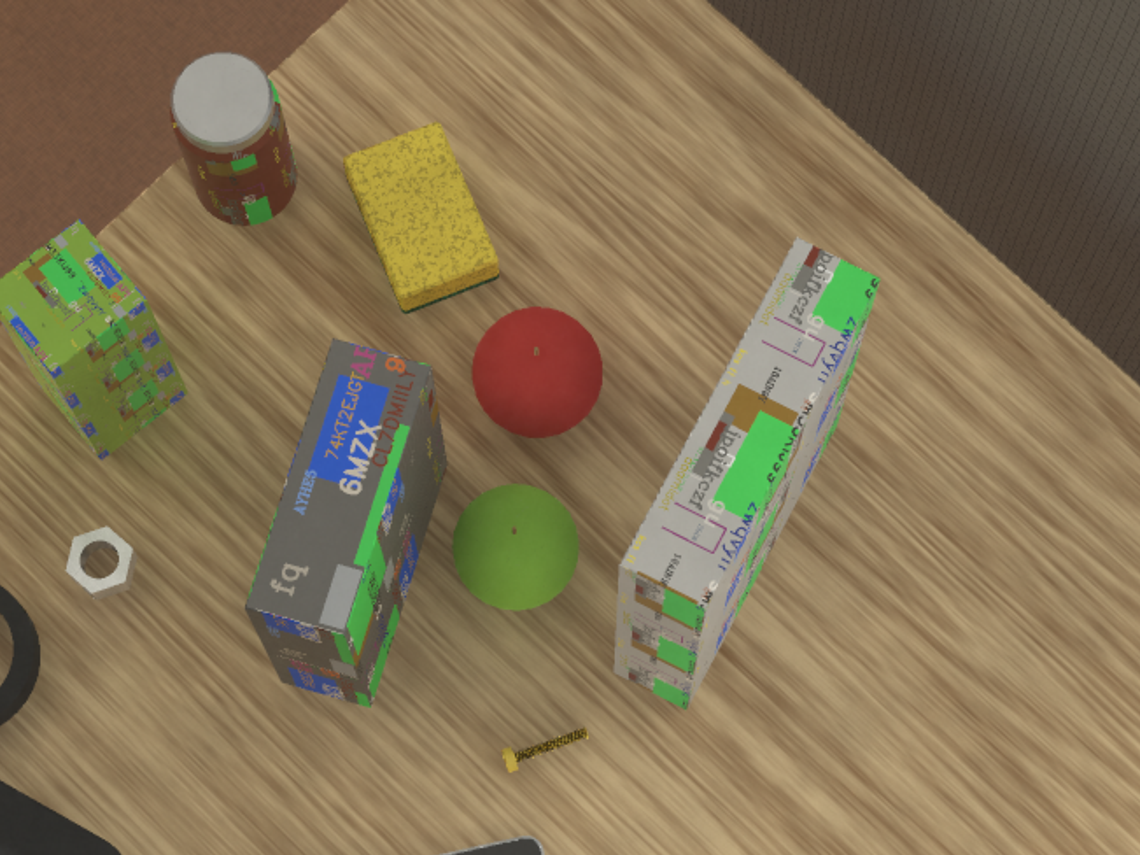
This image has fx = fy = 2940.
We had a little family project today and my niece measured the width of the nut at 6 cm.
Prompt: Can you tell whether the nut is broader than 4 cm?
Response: yes

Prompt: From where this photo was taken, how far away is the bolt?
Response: 231 cm

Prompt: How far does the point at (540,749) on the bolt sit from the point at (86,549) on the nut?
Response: 40 cm

